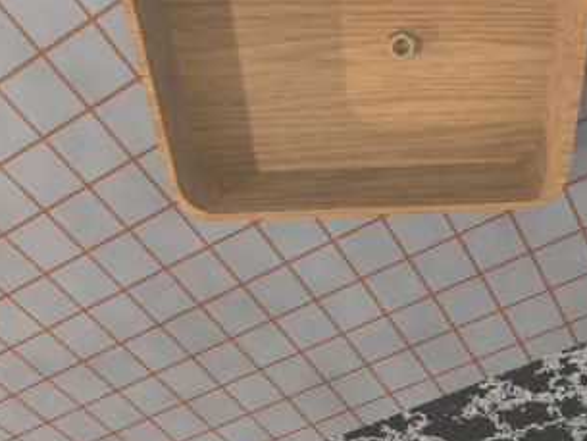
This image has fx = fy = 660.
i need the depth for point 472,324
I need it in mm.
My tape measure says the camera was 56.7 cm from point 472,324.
567 mm
